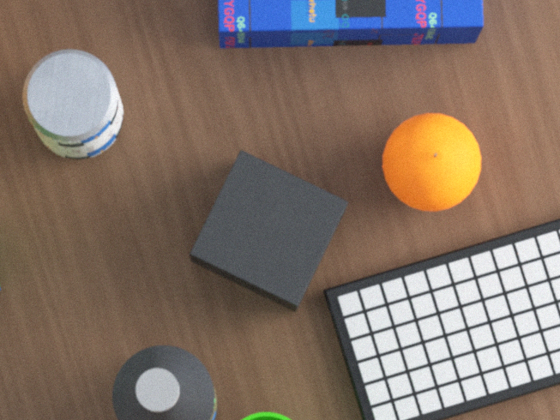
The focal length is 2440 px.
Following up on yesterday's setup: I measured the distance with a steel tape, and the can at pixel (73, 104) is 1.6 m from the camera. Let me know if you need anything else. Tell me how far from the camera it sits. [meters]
That's given as 1.6 m.

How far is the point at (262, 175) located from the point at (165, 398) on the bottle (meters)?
I get 0.26 m.

